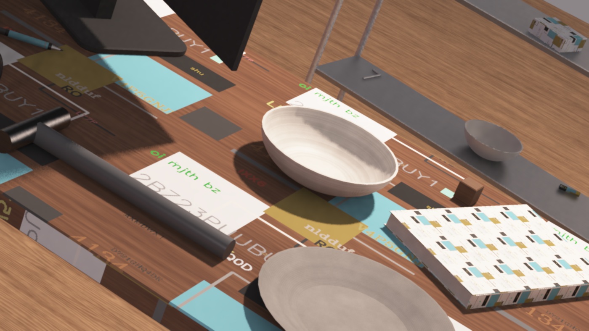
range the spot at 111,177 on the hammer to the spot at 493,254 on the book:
0.48 metres
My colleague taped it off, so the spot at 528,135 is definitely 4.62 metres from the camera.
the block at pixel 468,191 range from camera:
1.81 metres
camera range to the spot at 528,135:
4.62 metres
